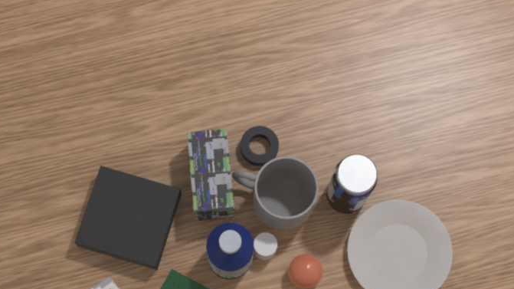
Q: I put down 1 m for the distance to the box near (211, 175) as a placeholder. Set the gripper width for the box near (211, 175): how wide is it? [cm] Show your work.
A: Depth ≈ 147.2 cm
Endpoints: (191, 176), (230, 173)
Apparent span = √((230 - 191)² + (176 - 173)²) = 39 px
Focal length ≈ 1020 px
Real span = depth · apparent span / focal length = 147.2 · 39 / 1020 = 5.6 cm
